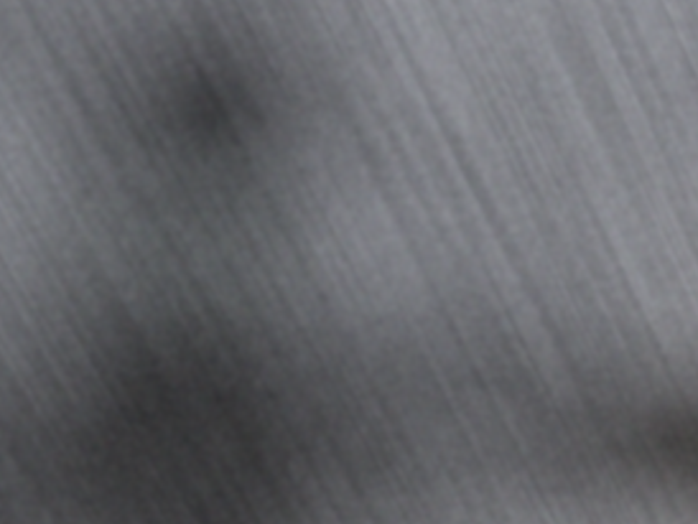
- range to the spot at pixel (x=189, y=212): 0.09 m
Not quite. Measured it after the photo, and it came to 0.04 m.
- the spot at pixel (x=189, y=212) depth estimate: 0.04 m
